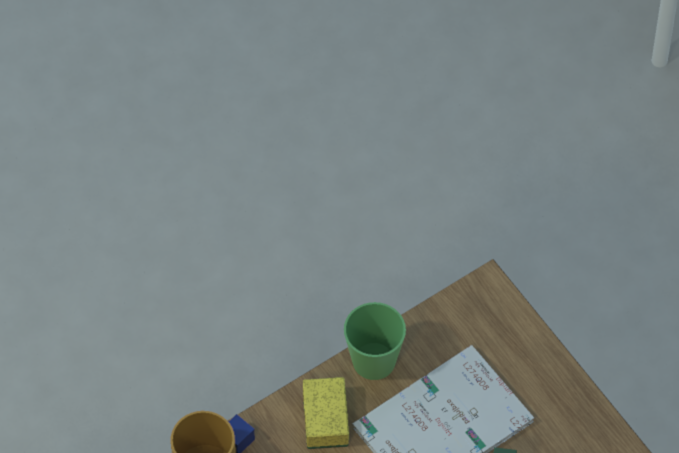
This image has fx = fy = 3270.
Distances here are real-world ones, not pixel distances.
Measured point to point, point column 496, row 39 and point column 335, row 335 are 0.65 metres apart.
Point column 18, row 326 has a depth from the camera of 5.46 metres.
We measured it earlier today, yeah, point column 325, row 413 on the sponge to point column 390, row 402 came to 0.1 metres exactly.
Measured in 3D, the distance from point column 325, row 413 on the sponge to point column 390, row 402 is 0.1 metres.
